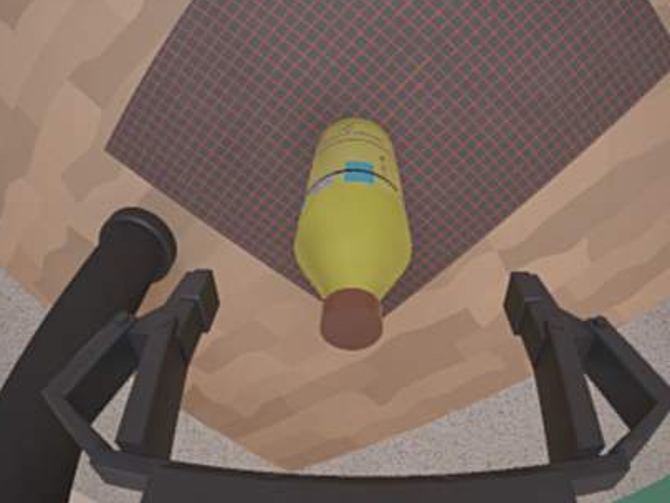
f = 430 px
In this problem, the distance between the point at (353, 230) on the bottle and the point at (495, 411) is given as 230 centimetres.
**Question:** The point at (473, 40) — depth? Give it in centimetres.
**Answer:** About 32.8 cm

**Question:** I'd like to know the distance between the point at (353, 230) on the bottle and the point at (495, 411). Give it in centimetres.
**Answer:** 230 cm

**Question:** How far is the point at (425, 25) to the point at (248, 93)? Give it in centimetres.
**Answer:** About 16.8 cm

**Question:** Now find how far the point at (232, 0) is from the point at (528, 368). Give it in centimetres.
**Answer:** About 59.2 cm

